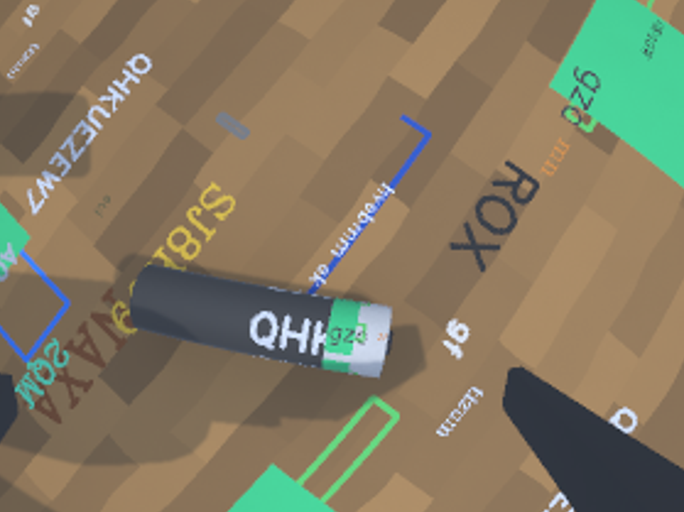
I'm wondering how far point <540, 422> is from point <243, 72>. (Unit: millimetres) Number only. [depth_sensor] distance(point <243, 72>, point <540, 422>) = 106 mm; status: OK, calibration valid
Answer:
106
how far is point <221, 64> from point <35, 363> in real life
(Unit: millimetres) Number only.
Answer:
94
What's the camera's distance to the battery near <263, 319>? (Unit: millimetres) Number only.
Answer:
107
